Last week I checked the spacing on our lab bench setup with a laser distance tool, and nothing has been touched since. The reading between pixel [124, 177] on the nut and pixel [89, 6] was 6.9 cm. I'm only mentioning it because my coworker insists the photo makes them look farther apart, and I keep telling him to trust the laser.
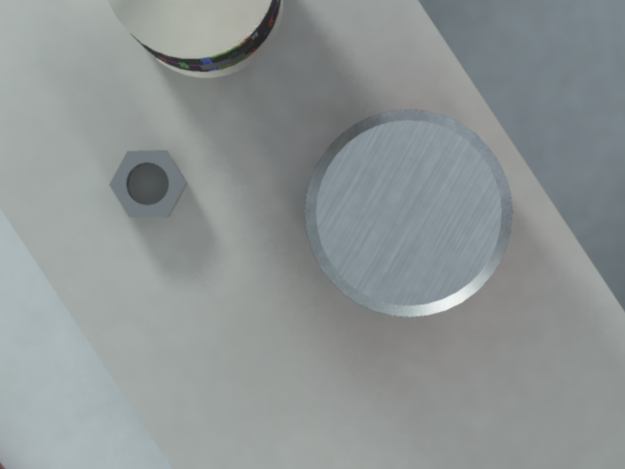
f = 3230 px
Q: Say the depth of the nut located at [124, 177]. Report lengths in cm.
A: 122.9
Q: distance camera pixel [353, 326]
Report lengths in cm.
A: 124.1
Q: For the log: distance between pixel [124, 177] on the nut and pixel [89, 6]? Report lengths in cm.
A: 6.9
